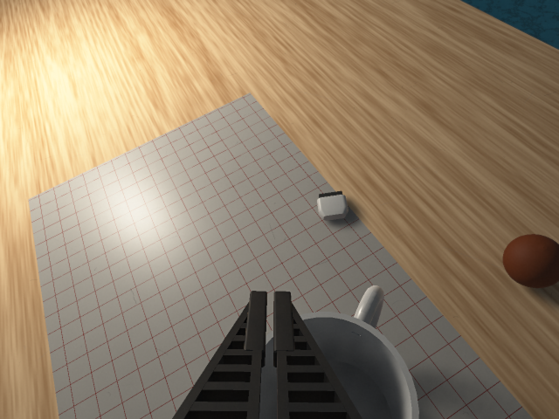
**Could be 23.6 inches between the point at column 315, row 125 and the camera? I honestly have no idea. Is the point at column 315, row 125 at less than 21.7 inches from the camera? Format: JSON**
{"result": true}

